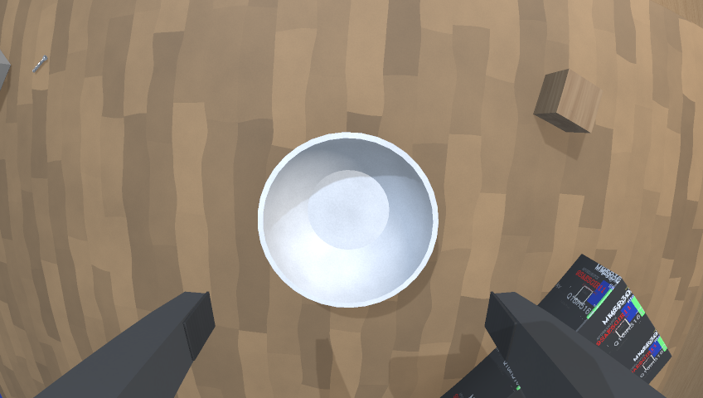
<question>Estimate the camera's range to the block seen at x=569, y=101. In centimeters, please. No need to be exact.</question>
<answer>That's 18 cm.</answer>
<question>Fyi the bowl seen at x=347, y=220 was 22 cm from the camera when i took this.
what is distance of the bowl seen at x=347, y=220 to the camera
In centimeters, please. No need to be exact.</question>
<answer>It's 22 cm, as stated.</answer>
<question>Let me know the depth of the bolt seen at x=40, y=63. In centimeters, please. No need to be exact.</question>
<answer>It's 20 cm away.</answer>
